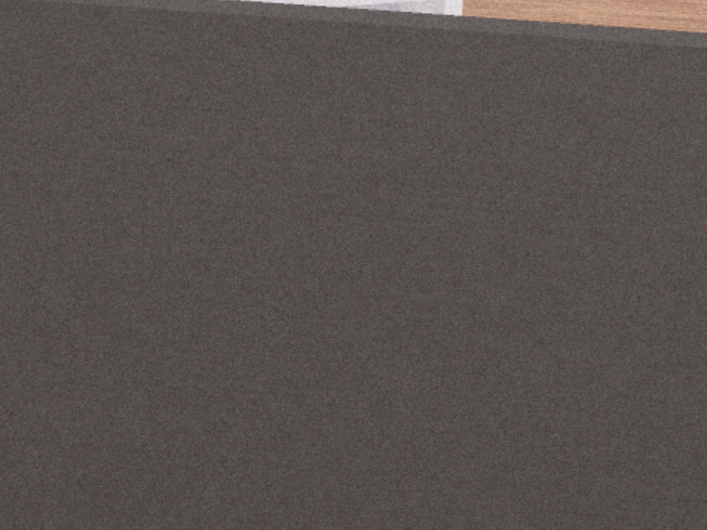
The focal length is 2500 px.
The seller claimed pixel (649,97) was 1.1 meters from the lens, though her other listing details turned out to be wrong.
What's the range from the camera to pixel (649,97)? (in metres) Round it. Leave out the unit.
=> 1.8
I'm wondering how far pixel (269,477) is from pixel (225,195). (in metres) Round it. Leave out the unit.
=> 0.3
